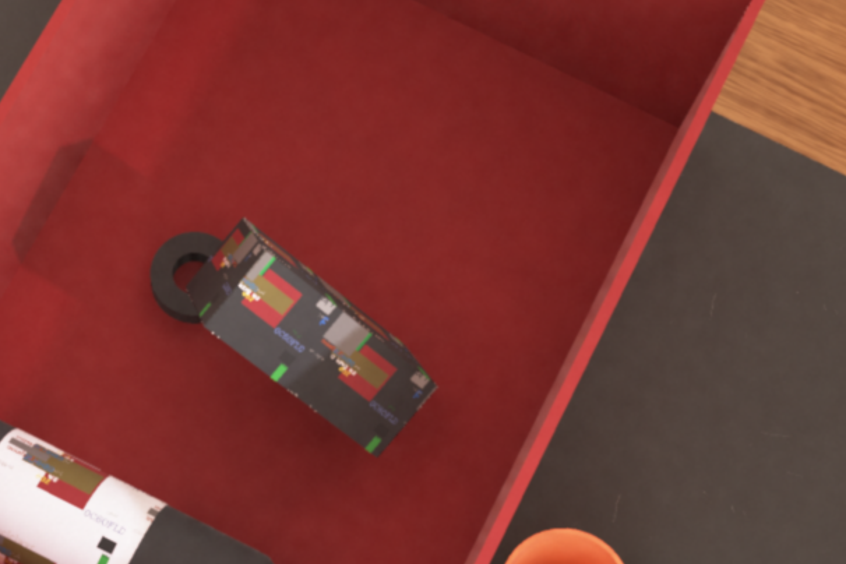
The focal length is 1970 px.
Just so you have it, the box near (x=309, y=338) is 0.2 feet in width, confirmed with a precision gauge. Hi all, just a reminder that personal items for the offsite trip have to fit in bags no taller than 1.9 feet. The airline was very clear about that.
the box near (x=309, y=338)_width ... 0.2 feet
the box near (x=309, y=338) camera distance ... 3.7 feet
